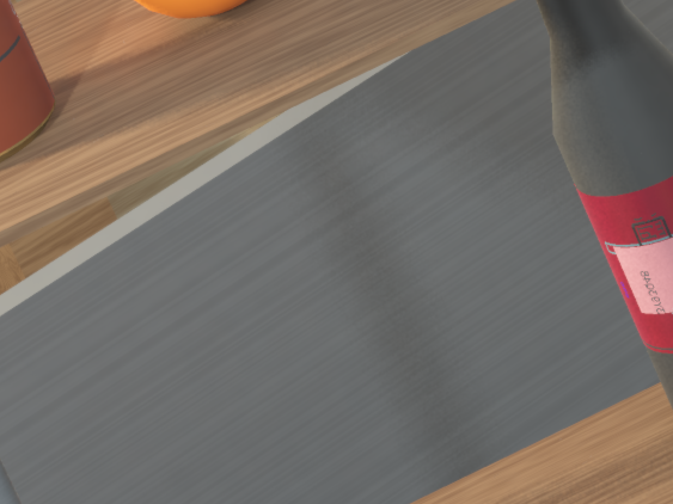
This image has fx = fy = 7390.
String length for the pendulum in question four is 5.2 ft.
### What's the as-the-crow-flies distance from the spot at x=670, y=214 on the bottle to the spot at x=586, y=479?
roughly 0.4 ft

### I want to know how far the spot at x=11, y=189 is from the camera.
roughly 9 ft

